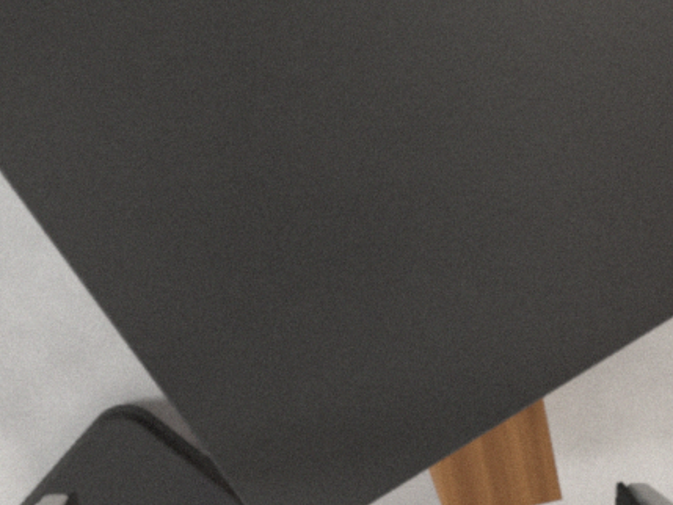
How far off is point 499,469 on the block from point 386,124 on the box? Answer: 0.102 m
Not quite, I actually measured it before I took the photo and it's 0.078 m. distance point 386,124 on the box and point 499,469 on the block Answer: 0.078 m
